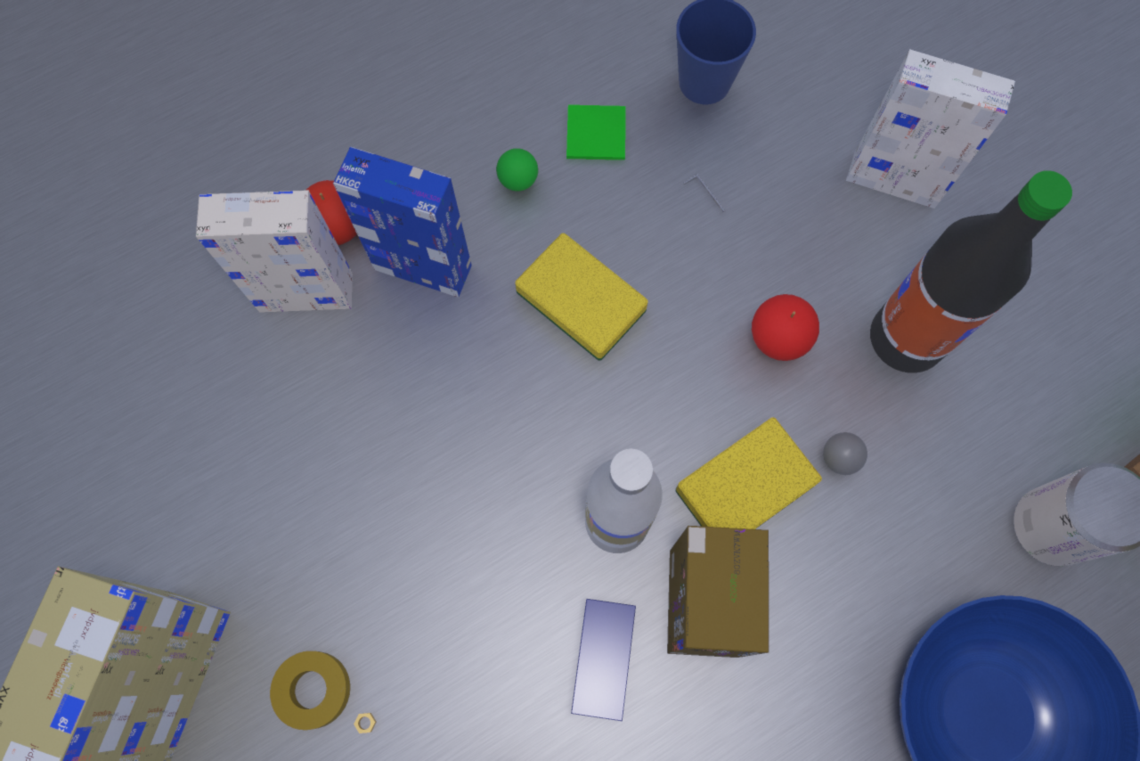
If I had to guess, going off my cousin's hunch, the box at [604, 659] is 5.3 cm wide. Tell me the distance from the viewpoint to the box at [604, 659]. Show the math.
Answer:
Physical size ~ 4.3 cm
Edges: (579, 656), (628, 663)
Apparent size = sqrt((628 - 579)**2 + (663 - 656)**2) = 49 px
Focal length ~ 980 px
Distance from the camera = focal length * physical size / apparent size = 980 * 4.3 / 49 = 86.0 cm
